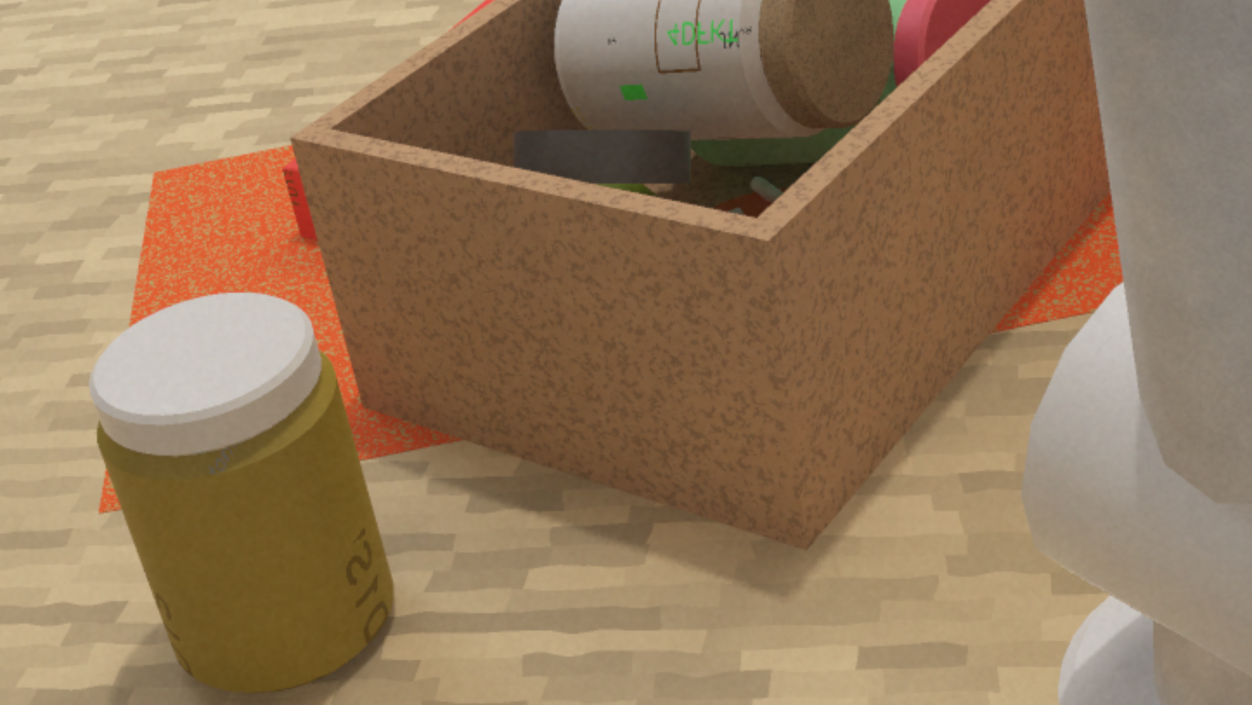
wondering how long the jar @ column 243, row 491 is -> 12.7 cm
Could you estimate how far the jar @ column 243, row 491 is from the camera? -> 55.4 cm
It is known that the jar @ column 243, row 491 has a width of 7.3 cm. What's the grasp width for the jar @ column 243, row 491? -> 7.3 cm
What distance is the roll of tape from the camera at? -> 66.1 cm
